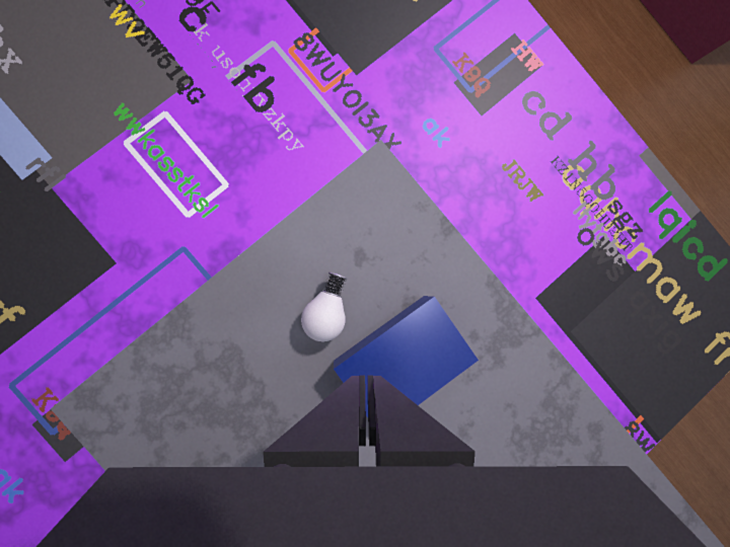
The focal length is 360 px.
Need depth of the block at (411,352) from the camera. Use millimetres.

196 mm

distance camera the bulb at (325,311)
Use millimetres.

194 mm

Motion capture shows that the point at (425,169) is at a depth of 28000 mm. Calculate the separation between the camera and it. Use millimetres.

28000 mm can't be right. It looks like about 226 mm.

